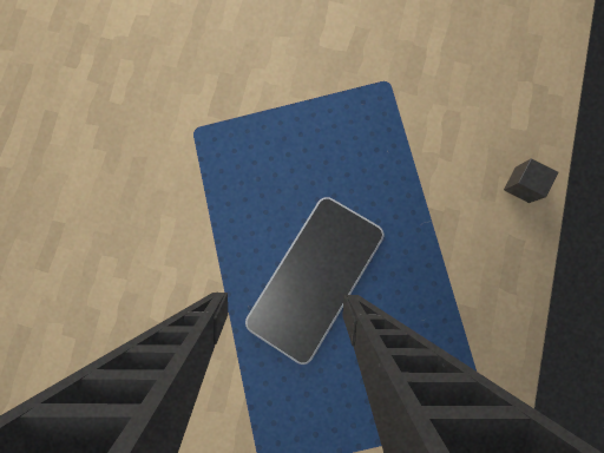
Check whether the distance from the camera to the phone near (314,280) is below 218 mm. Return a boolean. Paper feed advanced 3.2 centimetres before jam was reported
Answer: false
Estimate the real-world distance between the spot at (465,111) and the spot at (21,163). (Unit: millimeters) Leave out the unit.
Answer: 483
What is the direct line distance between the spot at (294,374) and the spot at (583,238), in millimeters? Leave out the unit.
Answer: 1291
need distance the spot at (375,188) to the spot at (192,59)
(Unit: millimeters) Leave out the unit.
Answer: 249
